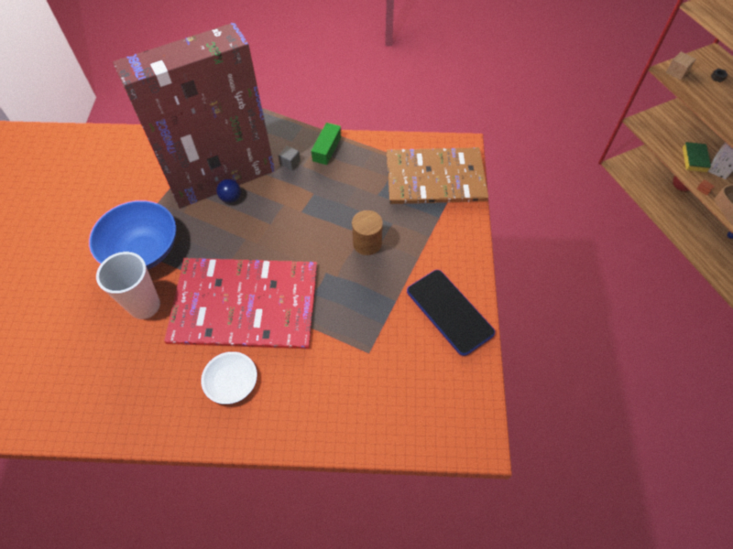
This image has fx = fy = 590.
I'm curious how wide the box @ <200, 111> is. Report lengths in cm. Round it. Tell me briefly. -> 19 cm wide.
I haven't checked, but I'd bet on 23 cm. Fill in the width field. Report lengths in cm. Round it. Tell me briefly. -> Close to 19 cm.
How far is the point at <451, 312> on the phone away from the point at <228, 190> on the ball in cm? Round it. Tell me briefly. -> Looks like 44 cm.
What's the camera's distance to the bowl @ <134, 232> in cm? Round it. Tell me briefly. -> 103 cm from the camera.
